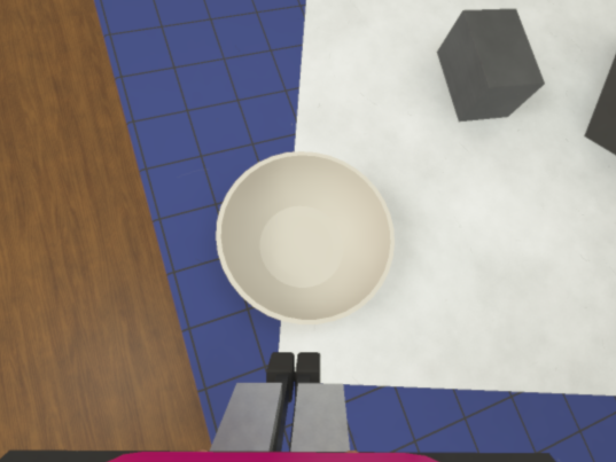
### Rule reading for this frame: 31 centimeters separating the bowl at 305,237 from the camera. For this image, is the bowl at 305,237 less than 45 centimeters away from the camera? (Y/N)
Y

